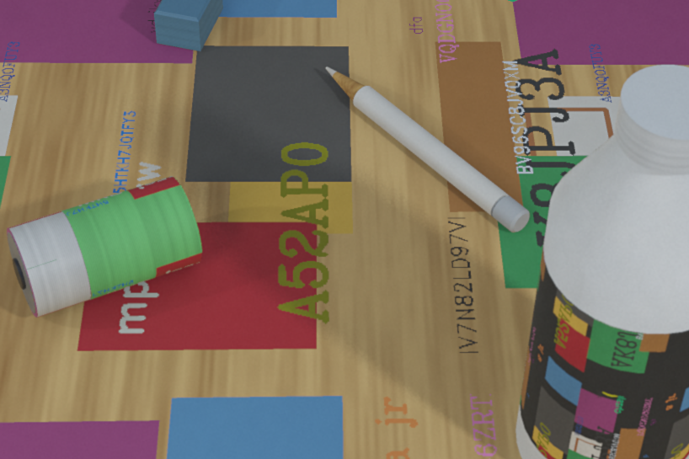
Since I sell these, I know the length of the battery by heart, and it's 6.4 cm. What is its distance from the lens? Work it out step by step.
True size ≈ 6.4 cm, as given
Opposite edges: (16, 274), (194, 215)
Size in pixels = √((194 - 16)² + (274 - 215)²) = 188 px
Focal length ≈ 1520 px
Depth = focal length · true size / size in pixels = 1520 · 6.4 / 188 = 51.7 cm
